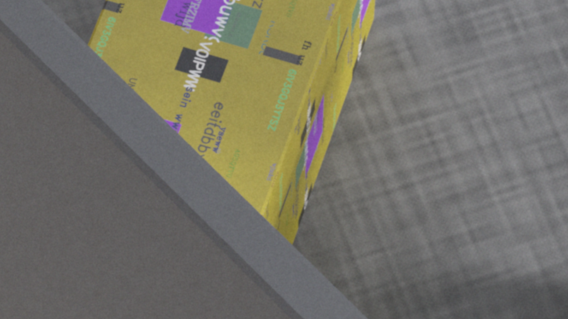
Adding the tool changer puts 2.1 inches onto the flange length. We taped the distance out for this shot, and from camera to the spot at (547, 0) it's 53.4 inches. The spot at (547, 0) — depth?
53.4 inches
